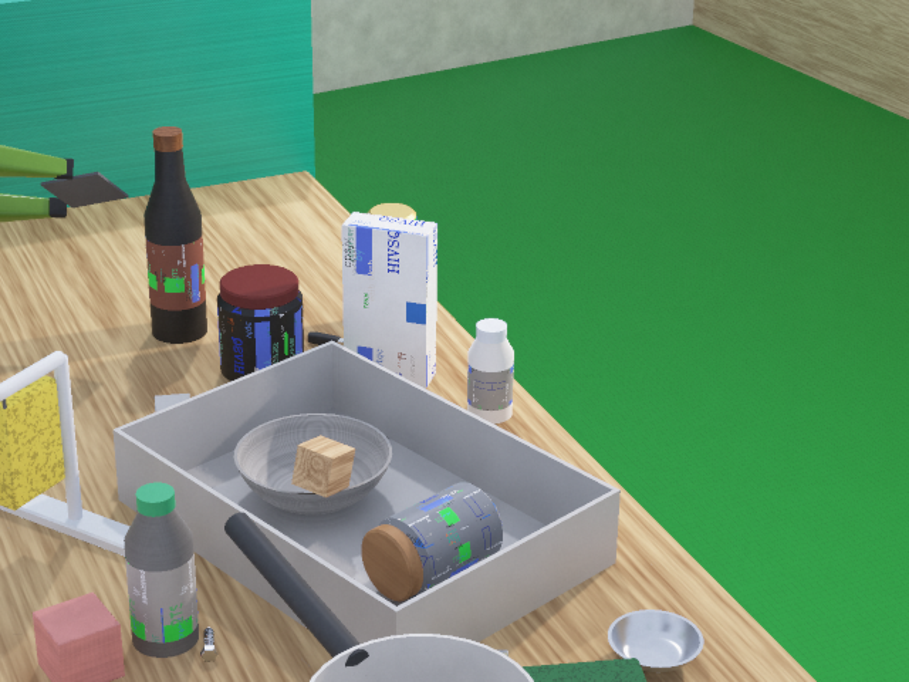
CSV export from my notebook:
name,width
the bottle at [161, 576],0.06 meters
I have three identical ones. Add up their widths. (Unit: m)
0.18
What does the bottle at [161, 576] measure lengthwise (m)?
0.17
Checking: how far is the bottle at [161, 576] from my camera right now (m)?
1.62
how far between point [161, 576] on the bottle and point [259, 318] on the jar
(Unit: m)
0.5
